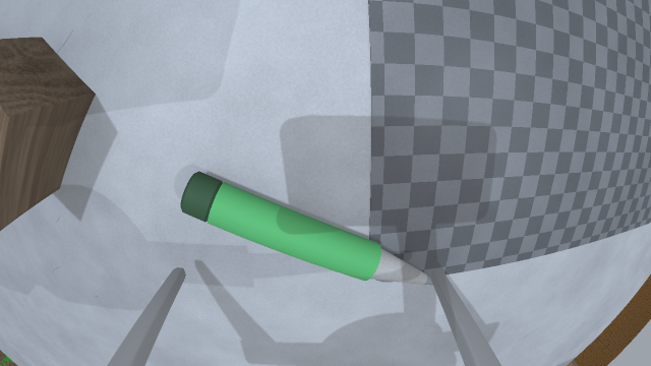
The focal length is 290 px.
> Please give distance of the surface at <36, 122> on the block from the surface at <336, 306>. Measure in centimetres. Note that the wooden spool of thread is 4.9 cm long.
14 cm.
